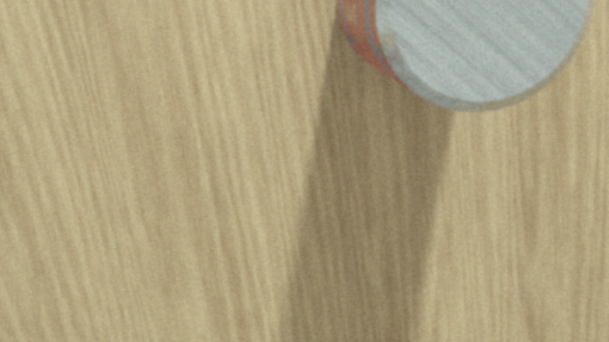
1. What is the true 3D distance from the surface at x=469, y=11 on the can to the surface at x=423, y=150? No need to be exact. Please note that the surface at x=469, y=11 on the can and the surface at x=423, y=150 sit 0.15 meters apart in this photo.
No need to estimate: it's 0.15 meters.
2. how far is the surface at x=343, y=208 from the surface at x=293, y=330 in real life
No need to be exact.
0.08 meters
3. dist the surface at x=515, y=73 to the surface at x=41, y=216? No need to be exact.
0.26 meters
